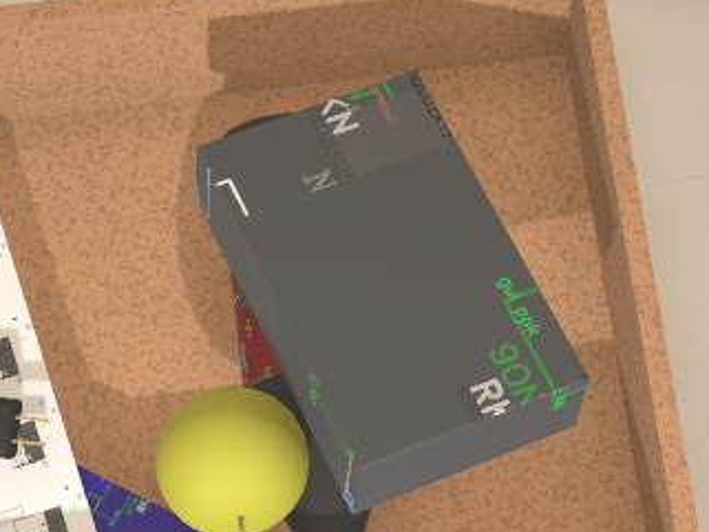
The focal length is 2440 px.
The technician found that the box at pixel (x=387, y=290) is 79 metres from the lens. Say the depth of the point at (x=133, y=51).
~1.37 metres
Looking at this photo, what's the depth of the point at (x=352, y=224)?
~1.25 metres
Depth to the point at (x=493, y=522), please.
~1.33 metres
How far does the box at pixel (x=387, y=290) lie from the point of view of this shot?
Roughly 1.24 metres. The 79 metres figure must have the wrong number or unit.
